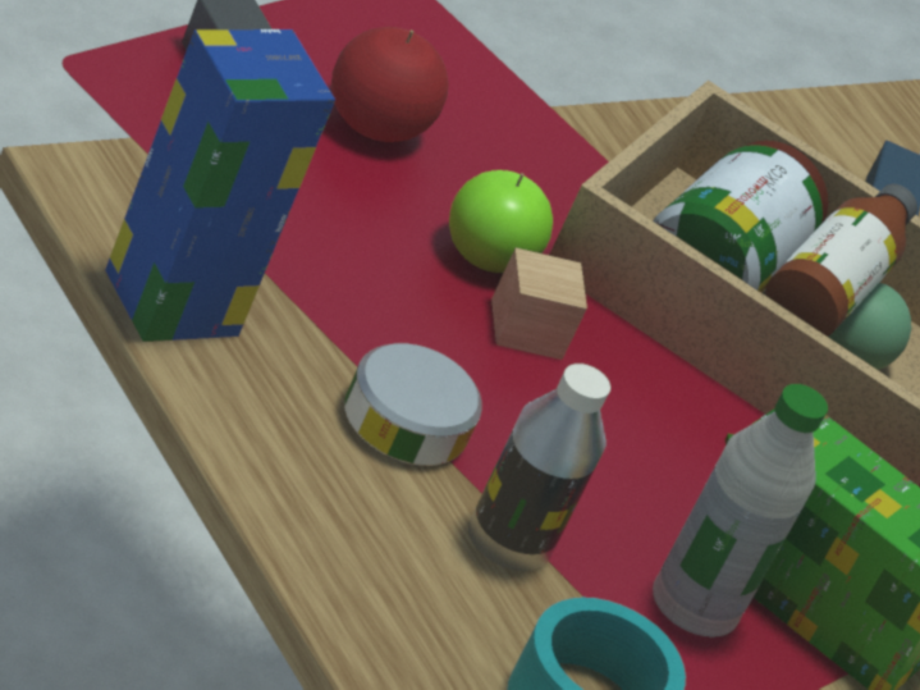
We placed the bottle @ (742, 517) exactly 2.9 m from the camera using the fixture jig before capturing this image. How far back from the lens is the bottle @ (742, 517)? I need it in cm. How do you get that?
Distance from the camera = 290.0 cm, as given
There's nothing to calculate: the depth is 290.0 cm.
